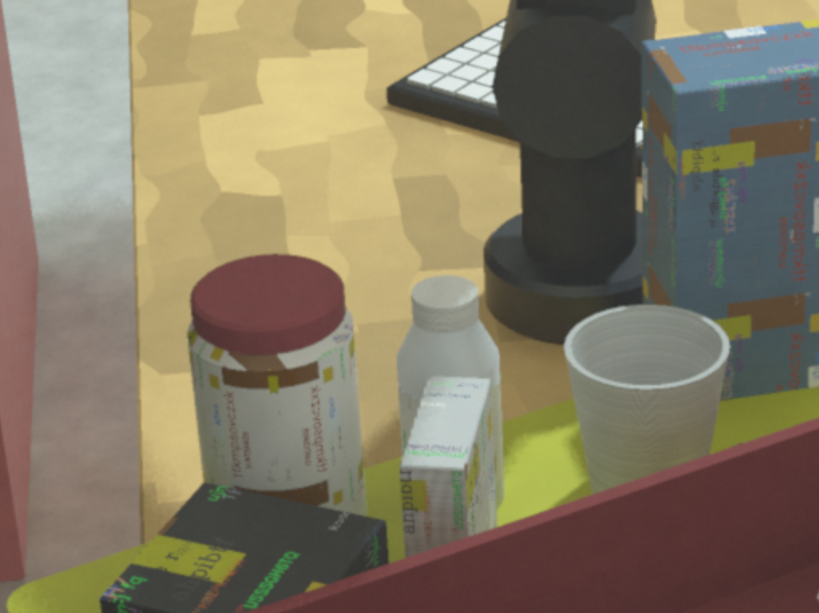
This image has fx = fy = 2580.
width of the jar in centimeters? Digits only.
7.3
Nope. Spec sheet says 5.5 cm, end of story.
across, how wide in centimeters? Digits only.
5.5
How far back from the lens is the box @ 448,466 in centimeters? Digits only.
81.3
